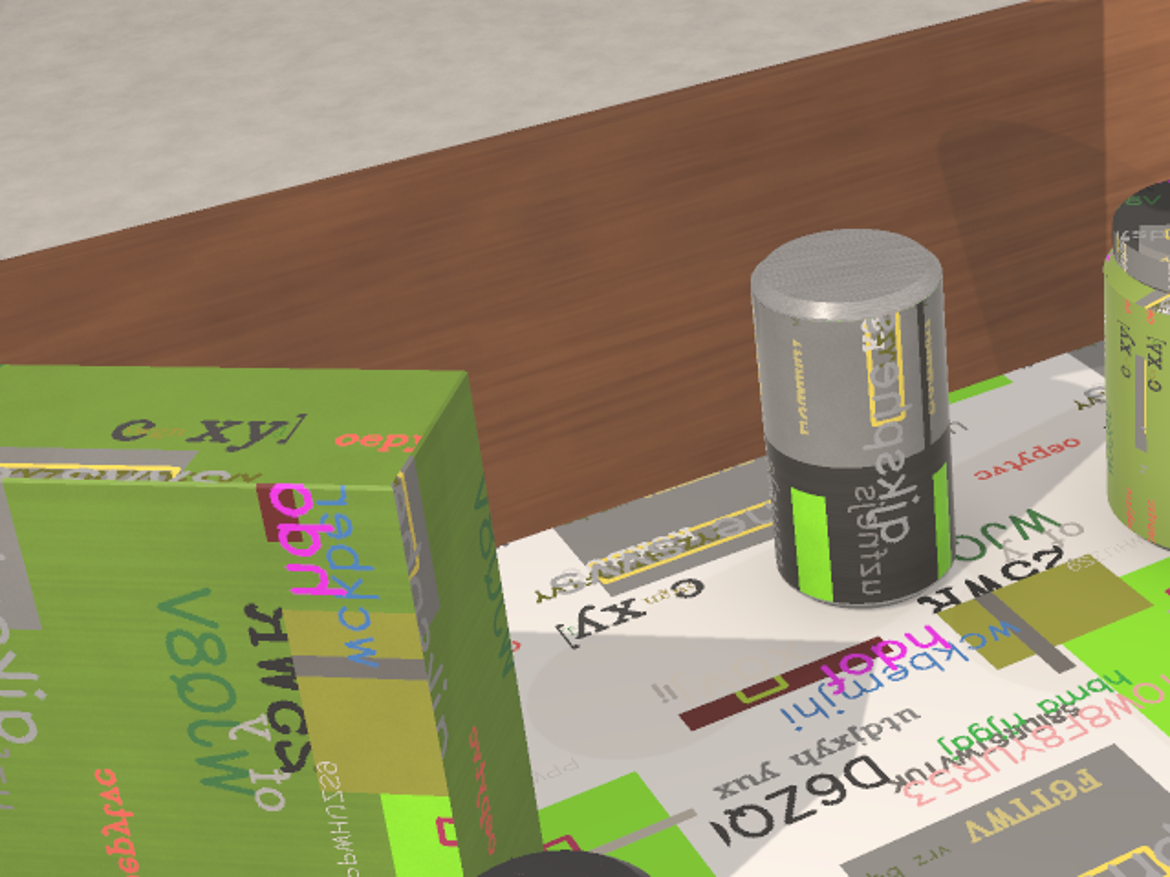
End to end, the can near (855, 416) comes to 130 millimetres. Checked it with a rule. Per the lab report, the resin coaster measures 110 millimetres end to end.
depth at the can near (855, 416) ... 706 millimetres
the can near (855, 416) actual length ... 130 millimetres
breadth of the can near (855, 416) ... 62 millimetres
